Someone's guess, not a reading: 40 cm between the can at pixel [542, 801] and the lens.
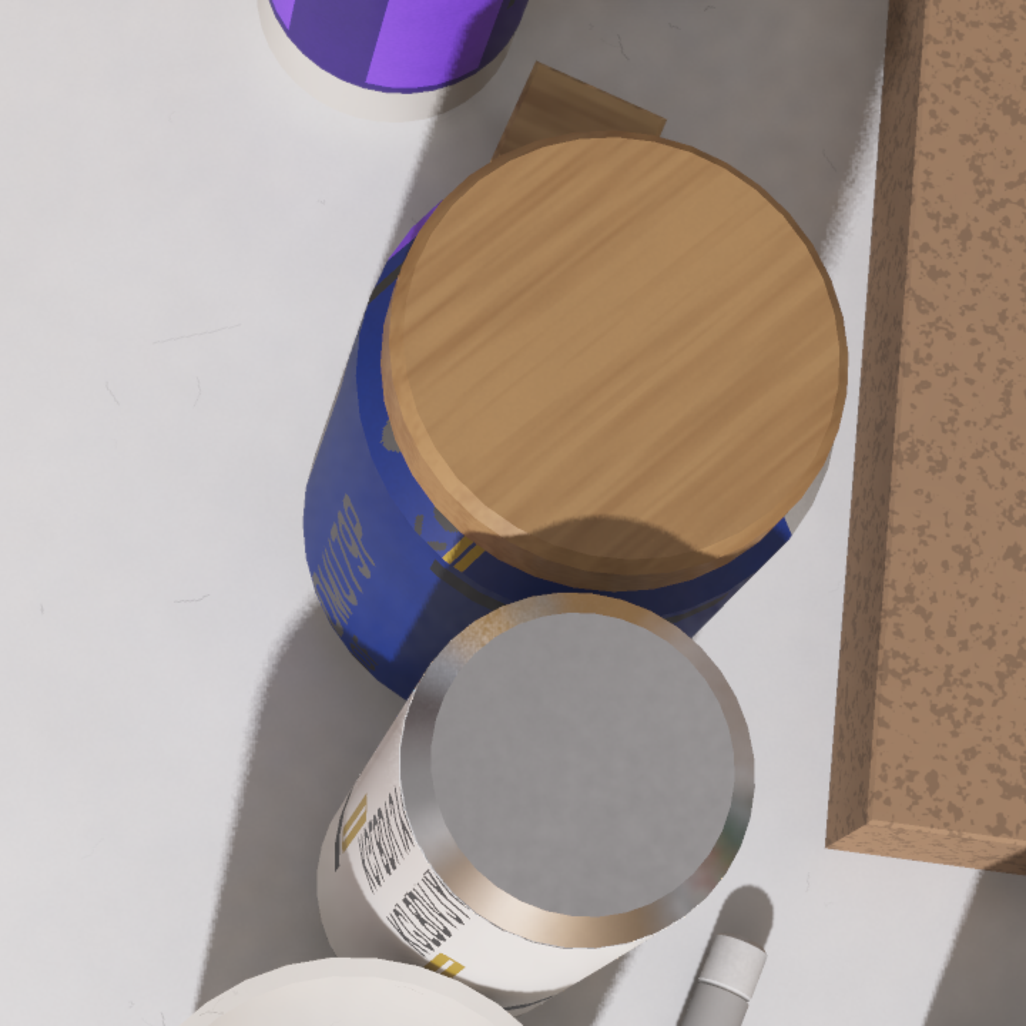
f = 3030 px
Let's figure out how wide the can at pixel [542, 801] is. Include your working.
Depth ≈ 44.2 cm
Edge pixels: (395, 721), (691, 909)
Span in the image = √((691 − 395)² + (909 − 721)²) = 351 px
True span = depth × span in the image ÷ focal length = 44.2 × 351 ÷ 3030 = 5.1 cm
